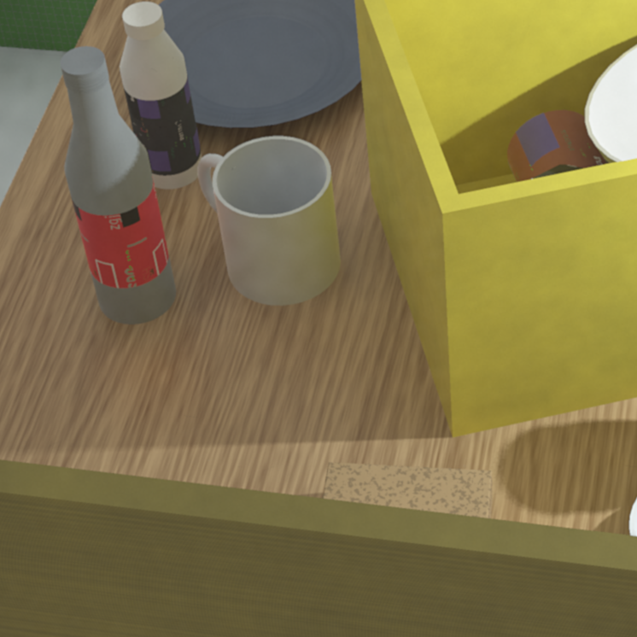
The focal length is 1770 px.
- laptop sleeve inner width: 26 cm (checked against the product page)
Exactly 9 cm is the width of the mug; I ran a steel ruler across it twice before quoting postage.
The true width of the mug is 9 cm.
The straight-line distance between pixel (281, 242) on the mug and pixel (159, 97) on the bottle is 17 cm.
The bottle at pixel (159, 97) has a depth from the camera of 140 cm.
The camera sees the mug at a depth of 133 cm.
